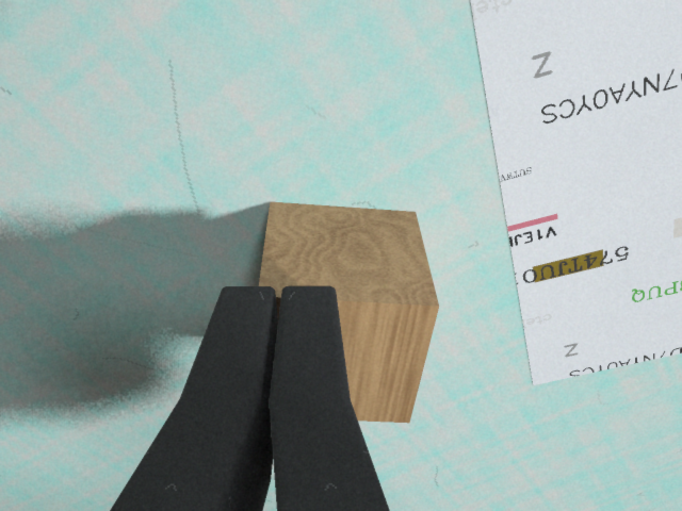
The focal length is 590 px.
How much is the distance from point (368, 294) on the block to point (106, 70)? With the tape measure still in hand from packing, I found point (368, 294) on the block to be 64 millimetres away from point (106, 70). 64 millimetres, going by the figure you gave.
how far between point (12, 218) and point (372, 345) I get 83 millimetres.
